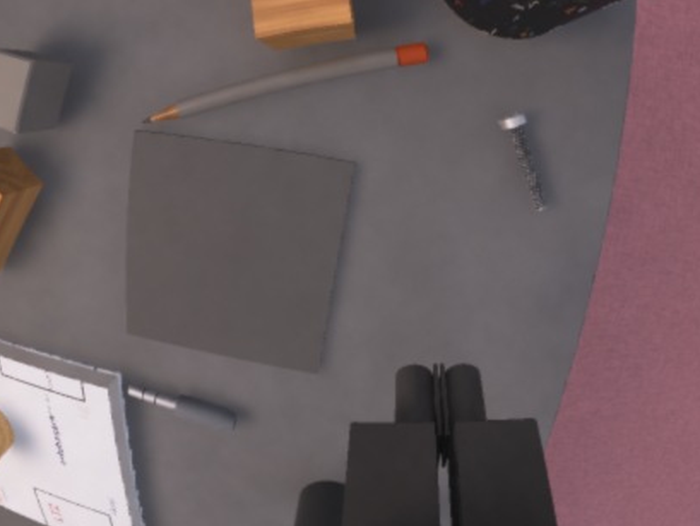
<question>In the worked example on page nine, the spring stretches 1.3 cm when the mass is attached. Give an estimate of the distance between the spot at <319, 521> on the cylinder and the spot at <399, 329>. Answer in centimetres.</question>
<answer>11.1 centimeters</answer>
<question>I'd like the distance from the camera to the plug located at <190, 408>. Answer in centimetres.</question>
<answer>23.2 centimeters</answer>
